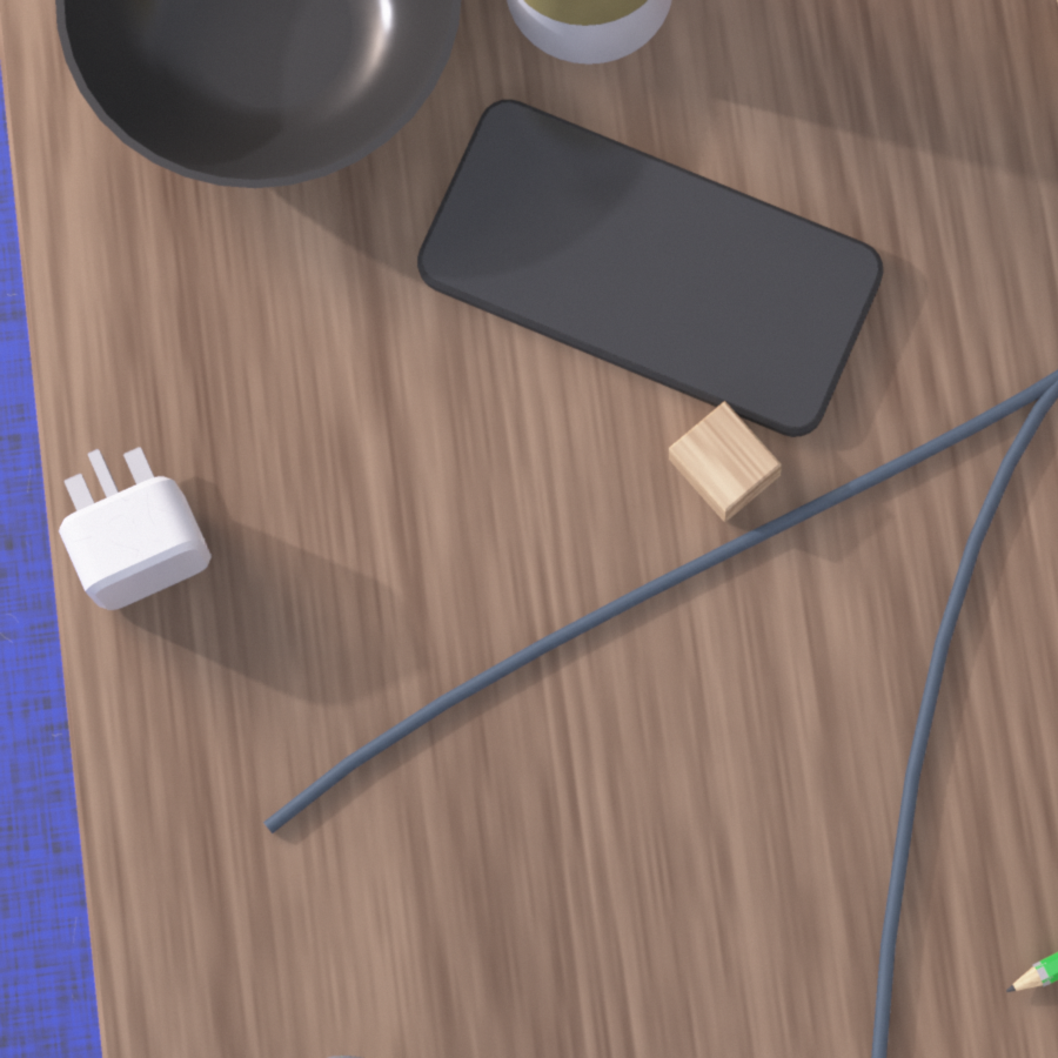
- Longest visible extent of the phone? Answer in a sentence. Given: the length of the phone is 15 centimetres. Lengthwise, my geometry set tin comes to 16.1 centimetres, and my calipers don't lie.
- It's 15 centimetres.
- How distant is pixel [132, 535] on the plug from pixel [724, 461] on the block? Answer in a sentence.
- It comes to 19.8 centimetres.
